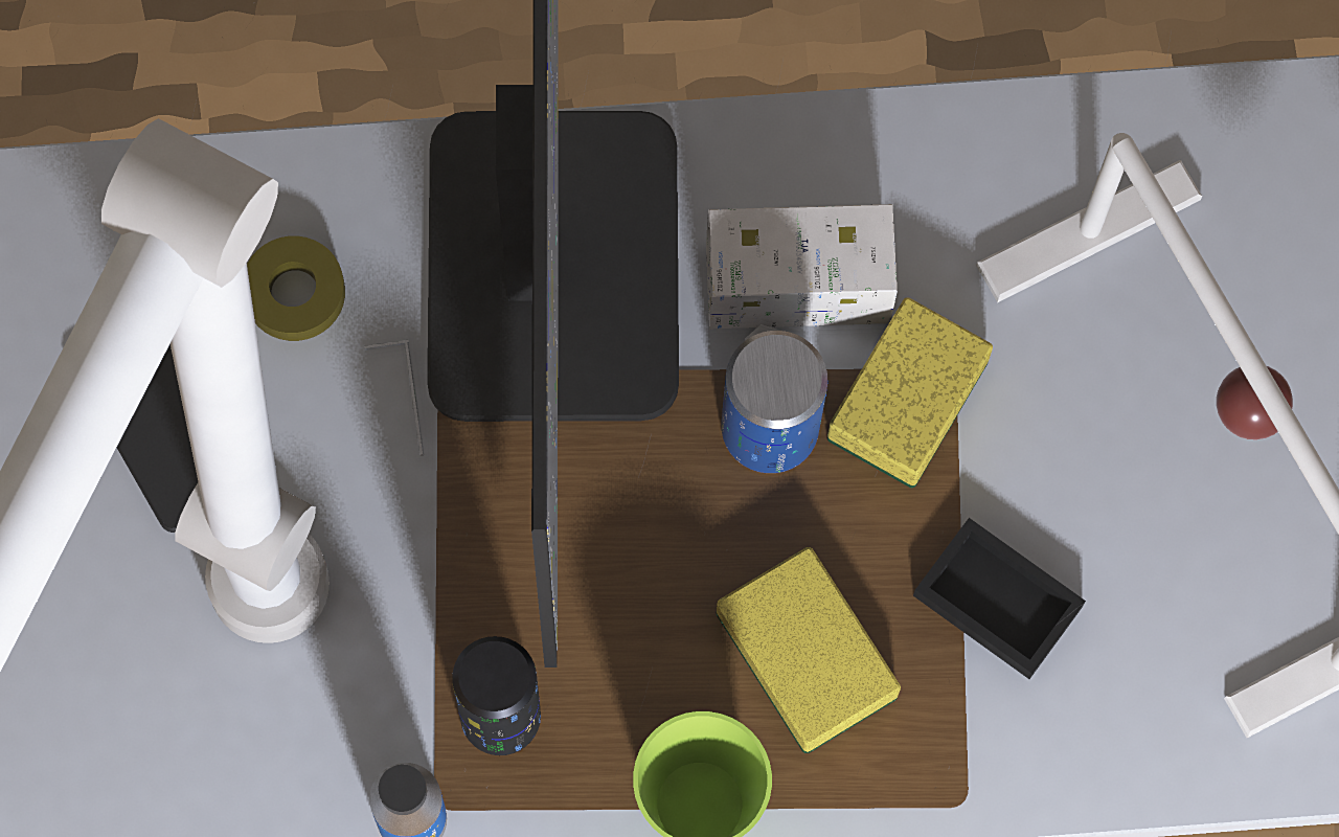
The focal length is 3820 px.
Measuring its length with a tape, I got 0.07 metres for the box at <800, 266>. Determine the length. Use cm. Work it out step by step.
Actual size = 7.0 cm, as given
No estimate is needed, so the answer is 7.0 cm.
